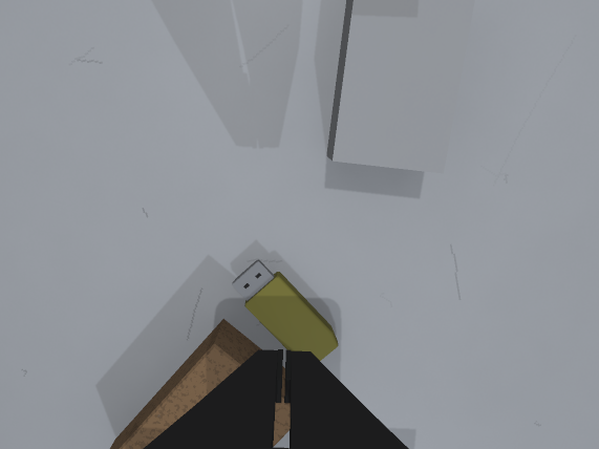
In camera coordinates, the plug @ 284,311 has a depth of 18.2cm.
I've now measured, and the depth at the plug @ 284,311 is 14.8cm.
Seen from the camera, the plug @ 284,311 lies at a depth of 14.8cm.
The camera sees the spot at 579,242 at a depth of 15.1cm.
